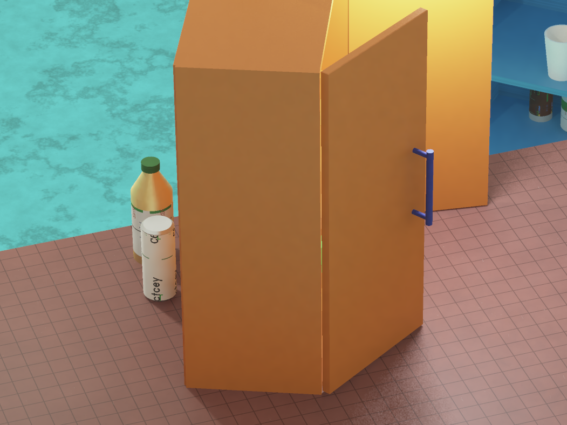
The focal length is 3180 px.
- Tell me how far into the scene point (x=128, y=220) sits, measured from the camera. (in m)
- About 6.61 m
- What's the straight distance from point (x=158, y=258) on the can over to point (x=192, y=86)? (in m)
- About 0.51 m
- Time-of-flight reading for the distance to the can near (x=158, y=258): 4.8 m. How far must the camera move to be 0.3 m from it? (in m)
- 4.5 m
